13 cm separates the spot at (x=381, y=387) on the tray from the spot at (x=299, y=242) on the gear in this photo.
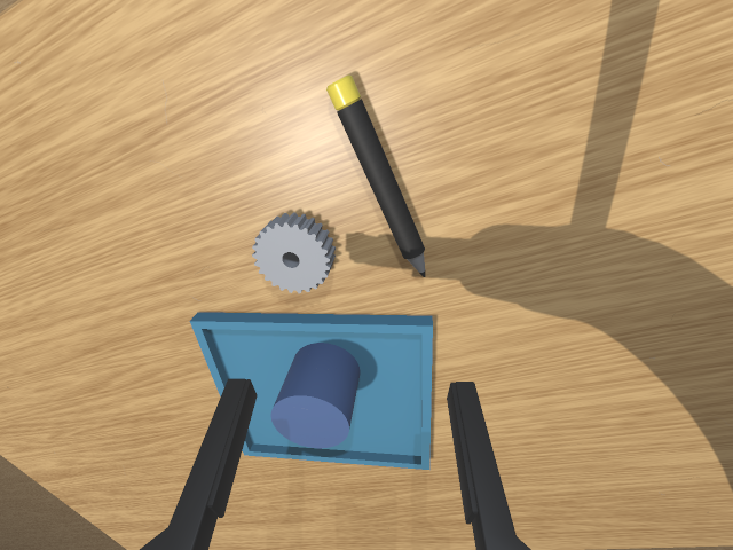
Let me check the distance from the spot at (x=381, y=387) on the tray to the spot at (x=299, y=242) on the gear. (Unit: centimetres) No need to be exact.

13 cm.

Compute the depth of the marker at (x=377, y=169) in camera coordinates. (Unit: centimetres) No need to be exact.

17 cm.

